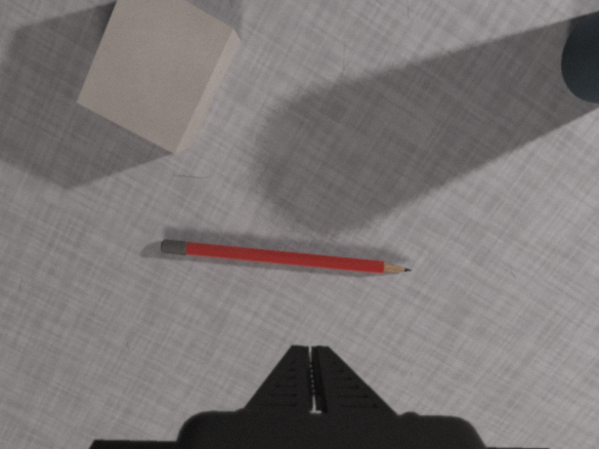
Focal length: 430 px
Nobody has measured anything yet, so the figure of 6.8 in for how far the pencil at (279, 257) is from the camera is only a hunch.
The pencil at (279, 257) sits 10 in from the camera.
